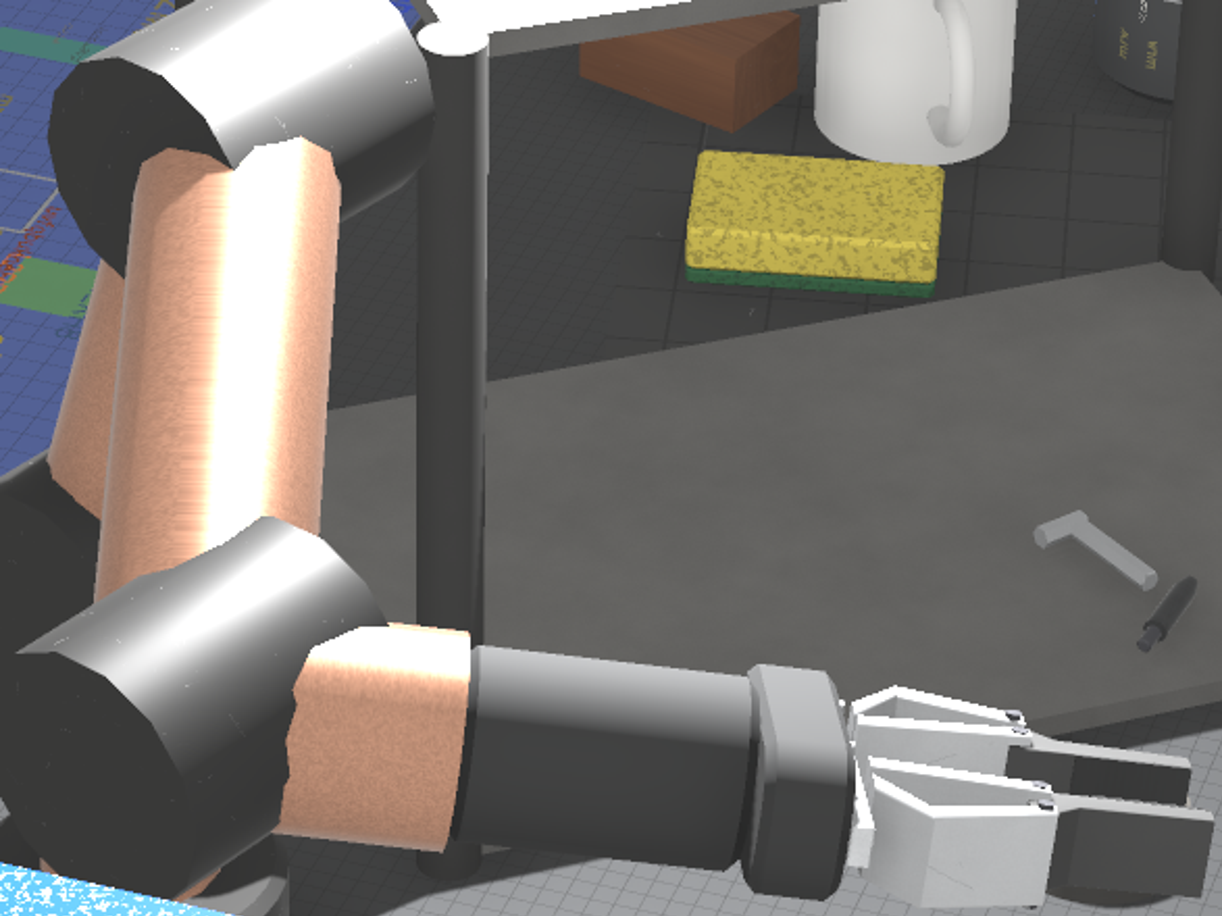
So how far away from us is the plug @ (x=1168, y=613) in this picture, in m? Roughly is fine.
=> 2.1 meters
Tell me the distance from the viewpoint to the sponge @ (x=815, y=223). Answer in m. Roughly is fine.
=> 2.3 meters
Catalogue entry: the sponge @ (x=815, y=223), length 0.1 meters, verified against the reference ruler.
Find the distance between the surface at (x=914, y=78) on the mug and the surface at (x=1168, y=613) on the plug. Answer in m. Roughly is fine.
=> 0.4 meters
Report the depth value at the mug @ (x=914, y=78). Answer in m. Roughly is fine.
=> 2.4 meters
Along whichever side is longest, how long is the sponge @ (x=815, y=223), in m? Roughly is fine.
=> 0.1 meters
